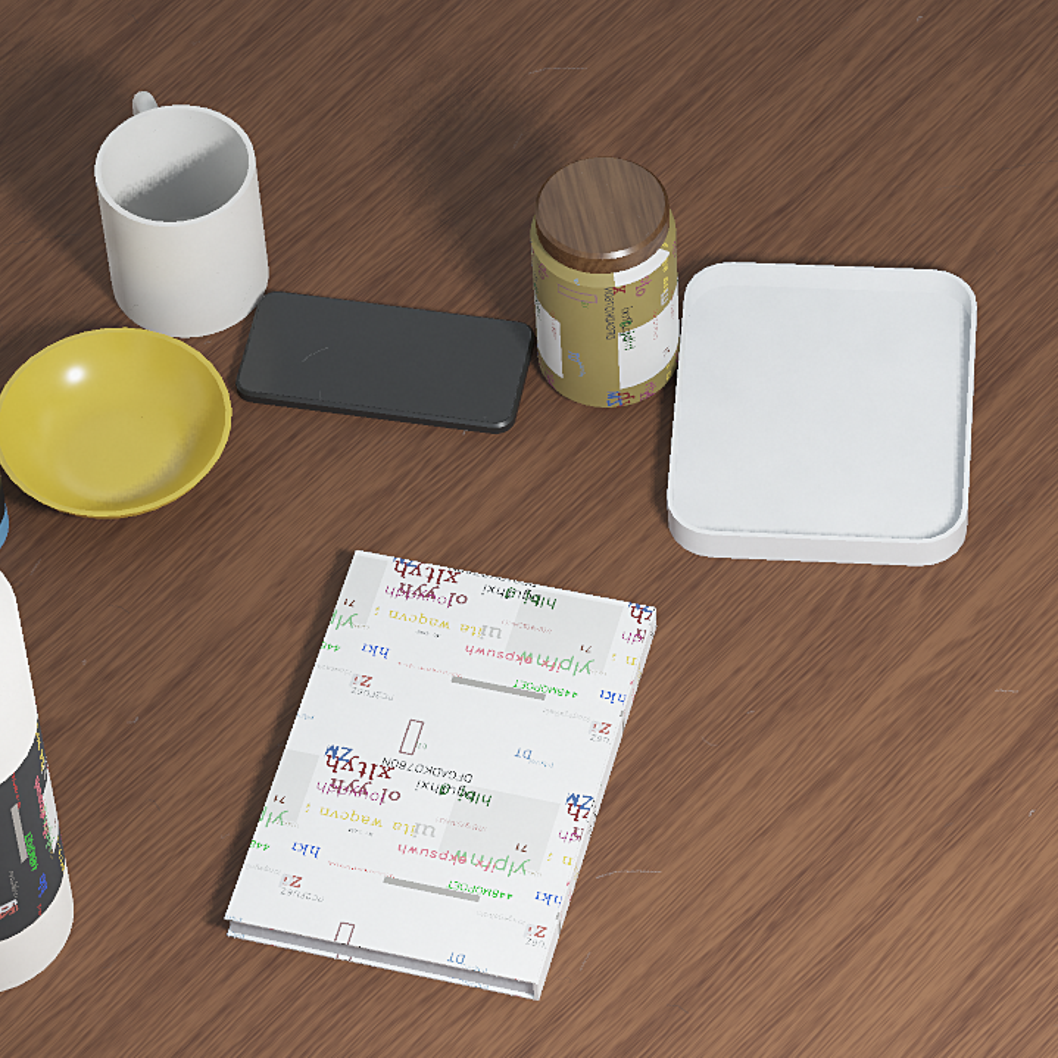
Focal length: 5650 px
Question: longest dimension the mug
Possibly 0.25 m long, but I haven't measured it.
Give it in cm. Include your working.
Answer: Depth: about 283.7 cm
Edges: (167, 106), (195, 335)
Span in pixels = sqrt((195 - 167)^2 + (335 - 106)^2) = 231 px
True span = depth * span in pixels / focal length = 283.7 * 231 / 5650 = 11.6 cm
